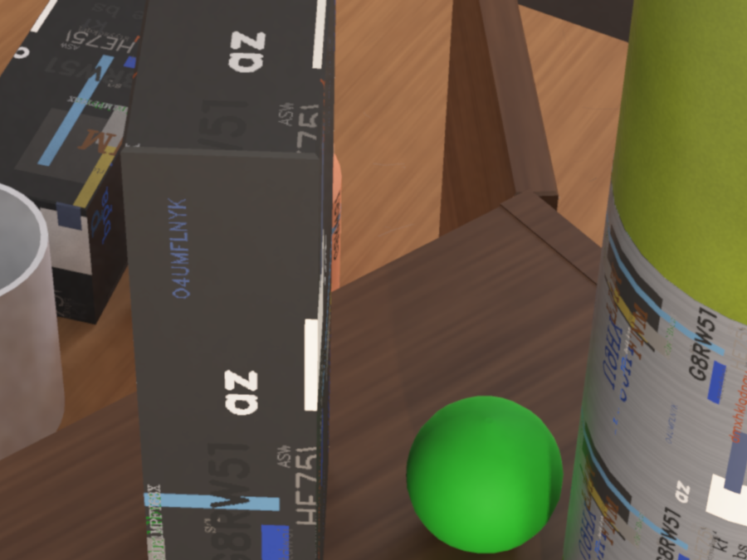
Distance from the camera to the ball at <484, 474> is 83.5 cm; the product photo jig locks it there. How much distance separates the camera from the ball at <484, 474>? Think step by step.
Depth = 83.5 cm, as given
No estimate is needed, so the answer is 83.5 cm.
